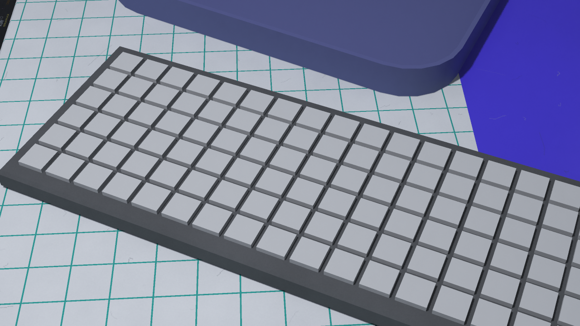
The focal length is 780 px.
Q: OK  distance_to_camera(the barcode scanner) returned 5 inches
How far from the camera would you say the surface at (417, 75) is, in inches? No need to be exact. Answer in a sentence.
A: The camera is separated from the surface at (417, 75) by 20 inches.
